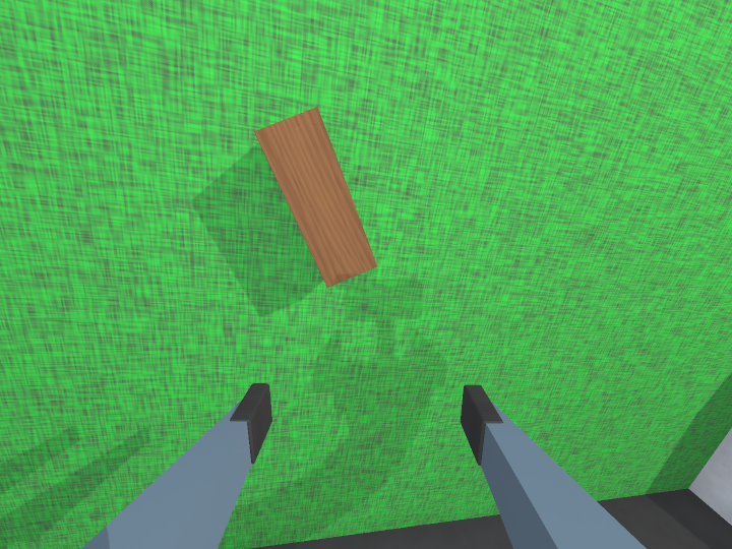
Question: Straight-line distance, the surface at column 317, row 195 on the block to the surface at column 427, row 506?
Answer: It comes to 21.5 in.

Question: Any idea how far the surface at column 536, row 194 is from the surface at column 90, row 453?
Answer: Straight line: 23 in.

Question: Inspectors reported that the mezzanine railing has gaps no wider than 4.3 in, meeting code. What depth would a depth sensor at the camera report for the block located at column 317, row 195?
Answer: About 9 in.

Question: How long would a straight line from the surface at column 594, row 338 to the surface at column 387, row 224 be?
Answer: About 14.3 in apart.

